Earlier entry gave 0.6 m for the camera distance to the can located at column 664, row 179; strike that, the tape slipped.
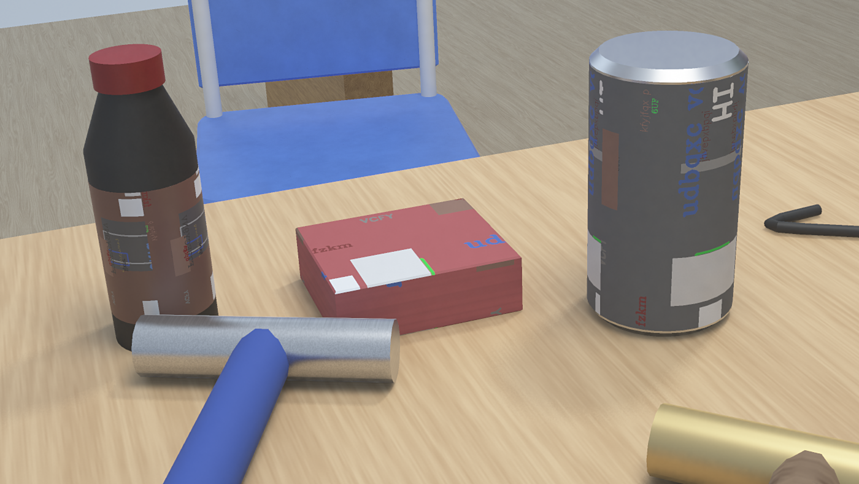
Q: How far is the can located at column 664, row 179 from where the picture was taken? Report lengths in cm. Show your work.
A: Real size ≈ 13.3 cm
Endpoints: (663, 336), (669, 31)
Size in the image = √((669 − 663)² + (336 − 31)²) = 305 px
Focal length ≈ 1220 px
Distance from the camera = focal length × real size ÷ size in the image = 1220 × 13.3 ÷ 305 = 53.2 cm
